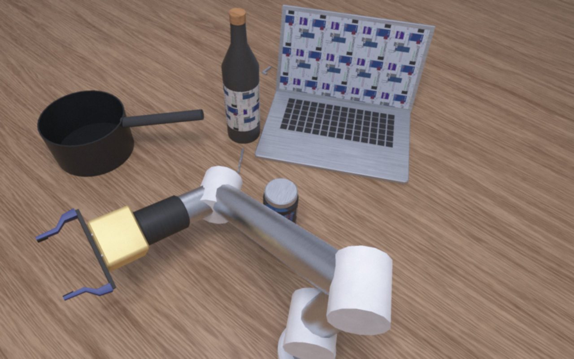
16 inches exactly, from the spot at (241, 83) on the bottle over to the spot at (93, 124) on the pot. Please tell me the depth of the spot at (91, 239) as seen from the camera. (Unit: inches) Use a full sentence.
The range from the camera to the spot at (91, 239) is 25.7 inches.

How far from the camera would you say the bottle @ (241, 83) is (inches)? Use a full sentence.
The scene depth at the bottle @ (241, 83) is 34.2 inches.

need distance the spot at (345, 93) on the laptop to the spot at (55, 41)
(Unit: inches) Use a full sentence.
The vector from the spot at (345, 93) on the laptop to the spot at (55, 41) has a length of 33.6 inches.

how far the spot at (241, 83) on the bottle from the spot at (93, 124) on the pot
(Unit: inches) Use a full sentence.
The straight-line distance between the spot at (241, 83) on the bottle and the spot at (93, 124) on the pot is 16 inches.

